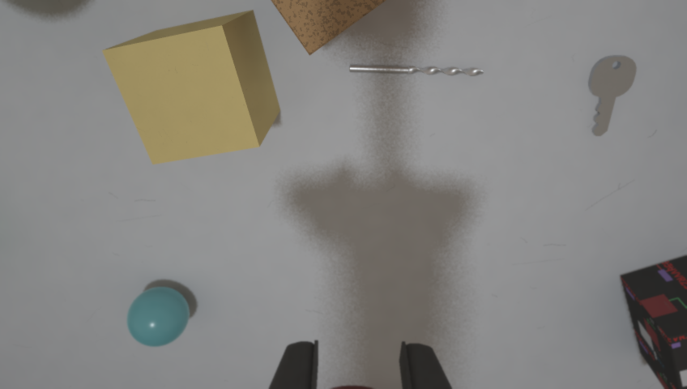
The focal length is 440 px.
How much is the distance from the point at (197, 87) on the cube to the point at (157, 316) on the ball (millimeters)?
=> 168
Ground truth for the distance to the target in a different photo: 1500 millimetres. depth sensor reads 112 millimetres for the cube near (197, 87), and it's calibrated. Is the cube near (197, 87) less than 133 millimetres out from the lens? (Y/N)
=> Y
